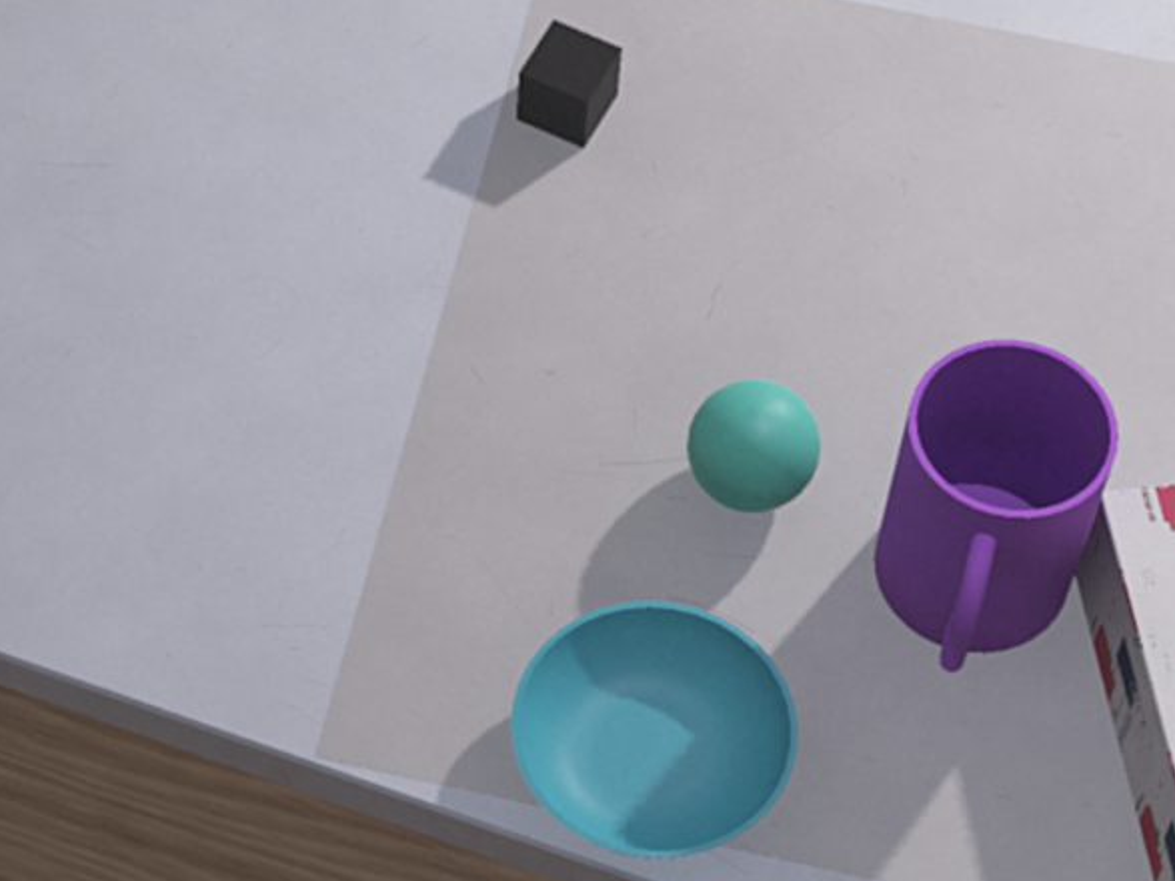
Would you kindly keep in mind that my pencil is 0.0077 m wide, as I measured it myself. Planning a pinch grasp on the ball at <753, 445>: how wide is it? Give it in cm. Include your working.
Depth ≈ 144.0 cm
Endpoints: (687, 445), (819, 445)
Apparent size = 819 - 687 = 132 px
Focal length ≈ 3440 px
True size = depth × apparent size / focal length = 144.0 × 132 / 3440 = 5.5 cm
